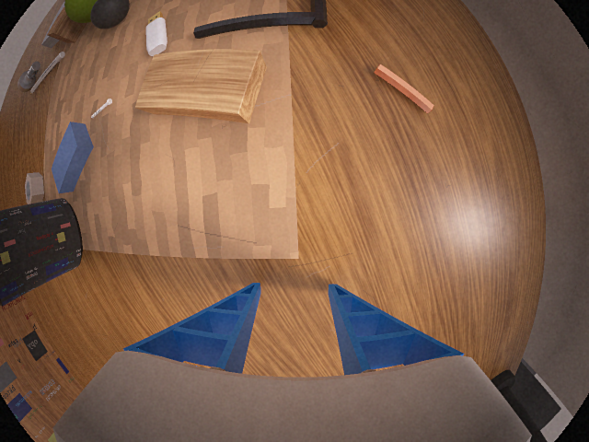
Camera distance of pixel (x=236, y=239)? about 118 millimetres
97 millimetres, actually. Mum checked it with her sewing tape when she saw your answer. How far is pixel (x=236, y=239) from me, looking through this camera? 97 millimetres
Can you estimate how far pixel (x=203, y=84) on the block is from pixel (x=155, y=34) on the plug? about 67 millimetres
